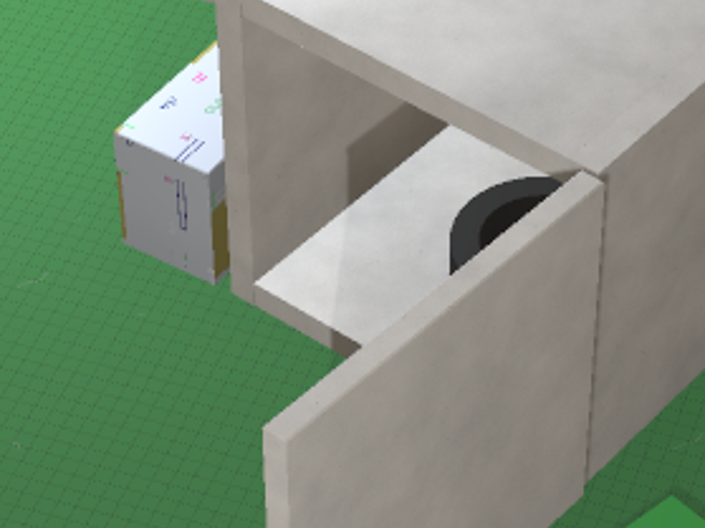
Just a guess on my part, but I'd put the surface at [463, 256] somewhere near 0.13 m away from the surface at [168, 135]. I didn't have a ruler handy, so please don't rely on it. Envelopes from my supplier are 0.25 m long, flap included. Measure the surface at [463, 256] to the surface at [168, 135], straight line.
~0.18 m.
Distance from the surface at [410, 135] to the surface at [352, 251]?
~0.09 m.
